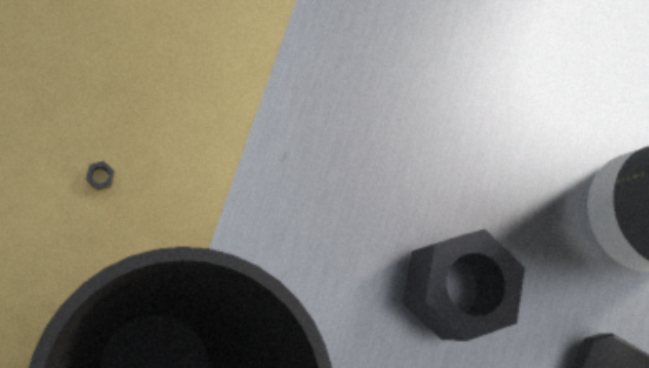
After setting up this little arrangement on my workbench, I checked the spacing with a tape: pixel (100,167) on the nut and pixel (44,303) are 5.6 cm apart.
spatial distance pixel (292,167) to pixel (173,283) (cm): 11
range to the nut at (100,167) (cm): 24.2
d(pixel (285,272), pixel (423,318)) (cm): 5.9
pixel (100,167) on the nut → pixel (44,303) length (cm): 5.6
